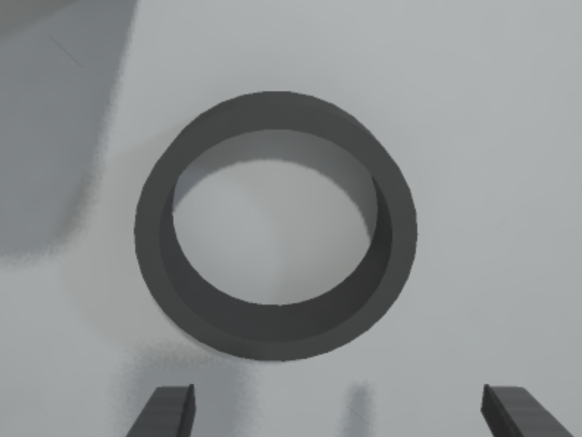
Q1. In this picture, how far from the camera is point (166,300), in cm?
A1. approx. 17.1 centimetres

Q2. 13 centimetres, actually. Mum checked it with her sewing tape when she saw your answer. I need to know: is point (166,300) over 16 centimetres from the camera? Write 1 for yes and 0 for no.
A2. 0

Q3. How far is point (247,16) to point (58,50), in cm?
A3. approx. 4.9 centimetres

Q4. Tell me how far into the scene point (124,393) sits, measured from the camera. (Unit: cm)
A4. approx. 16.3 centimetres

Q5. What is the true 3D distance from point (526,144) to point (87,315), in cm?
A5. approx. 13.6 centimetres

